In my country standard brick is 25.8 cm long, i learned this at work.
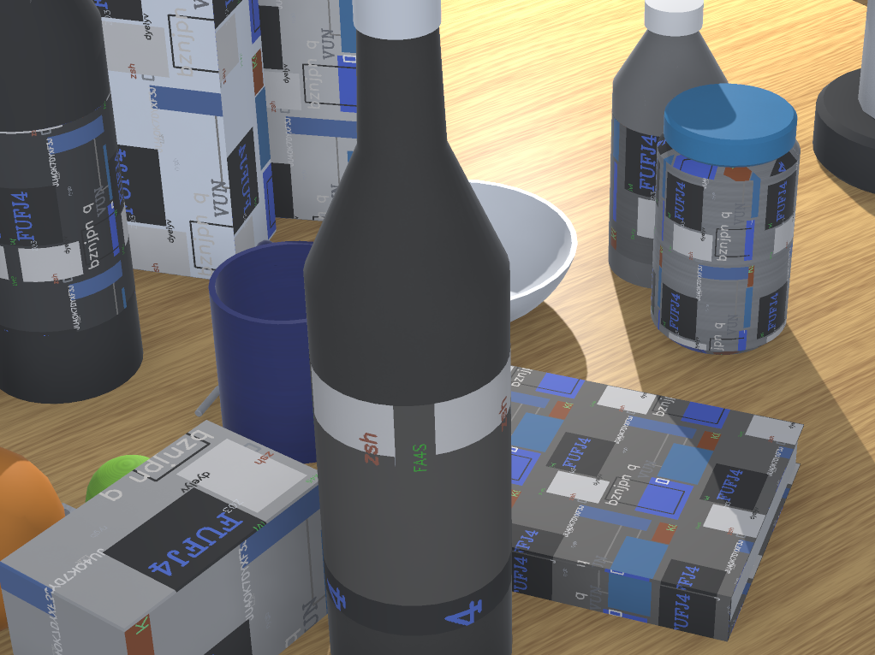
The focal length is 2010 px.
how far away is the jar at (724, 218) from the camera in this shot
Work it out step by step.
Actual size: about 6.9 cm
Edge pixels: (654, 216), (793, 221)
Apparent size = sqrt((793 - 654)^2 + (221 - 216)^2) = 139 px
Distance = focal length * actual size / apparent size = 2010 * 6.9 / 139 = 99.8 cm
